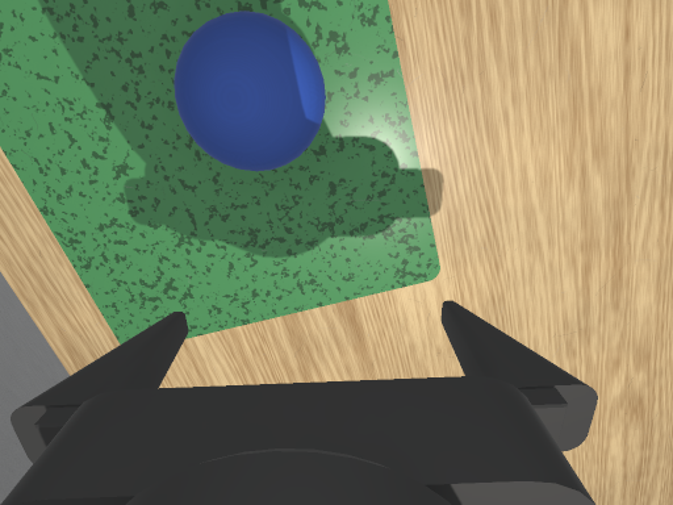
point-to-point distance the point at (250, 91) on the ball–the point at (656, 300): 11.1 inches
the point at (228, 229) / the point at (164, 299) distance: 2.7 inches
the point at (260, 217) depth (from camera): 9.2 inches
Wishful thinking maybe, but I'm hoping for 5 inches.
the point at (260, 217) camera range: 9.2 inches
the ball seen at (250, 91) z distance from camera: 5.7 inches
